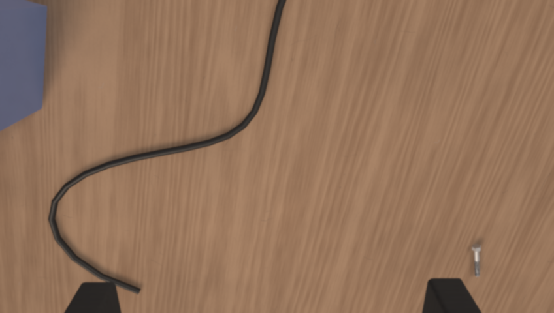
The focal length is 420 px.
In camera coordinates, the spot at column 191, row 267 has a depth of 26 cm.
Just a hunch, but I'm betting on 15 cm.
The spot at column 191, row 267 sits 26 cm from the camera.
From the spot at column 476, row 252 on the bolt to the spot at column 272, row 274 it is 12.5 cm.
